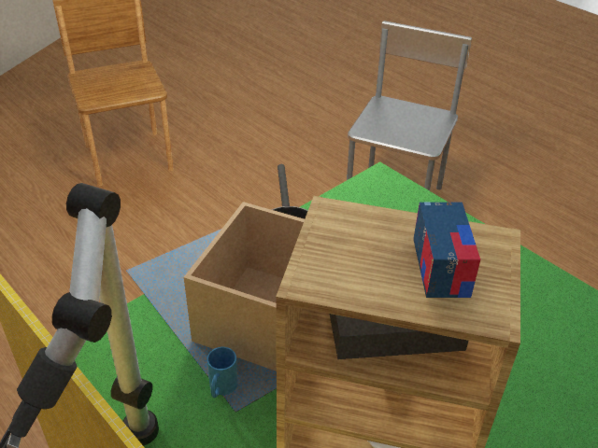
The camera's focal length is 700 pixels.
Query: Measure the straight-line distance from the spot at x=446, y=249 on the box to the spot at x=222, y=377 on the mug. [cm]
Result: Approximately 75.2 cm.
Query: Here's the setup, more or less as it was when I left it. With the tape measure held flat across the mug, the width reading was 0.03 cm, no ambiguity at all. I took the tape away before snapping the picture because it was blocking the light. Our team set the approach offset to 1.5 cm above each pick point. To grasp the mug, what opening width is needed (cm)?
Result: That 0.03 cm doesn't fit this picture. I'd estimate 6.4 cm.
